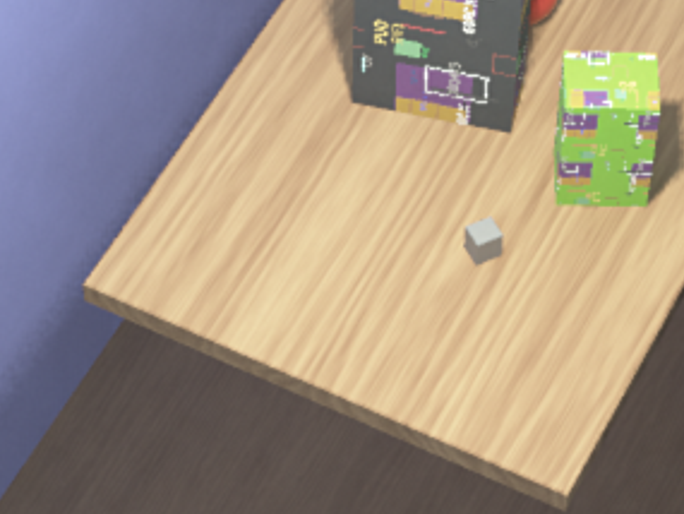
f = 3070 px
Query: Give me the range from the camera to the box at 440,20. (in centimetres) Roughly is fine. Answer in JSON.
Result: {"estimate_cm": 289}
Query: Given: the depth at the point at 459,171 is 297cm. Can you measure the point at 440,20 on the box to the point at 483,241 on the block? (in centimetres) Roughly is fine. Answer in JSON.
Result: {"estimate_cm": 21}
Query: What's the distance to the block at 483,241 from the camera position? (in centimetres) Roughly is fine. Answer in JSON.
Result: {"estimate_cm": 288}
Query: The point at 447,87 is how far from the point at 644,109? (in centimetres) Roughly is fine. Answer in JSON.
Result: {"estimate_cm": 23}
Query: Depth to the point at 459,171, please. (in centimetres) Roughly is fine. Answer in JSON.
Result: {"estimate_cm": 297}
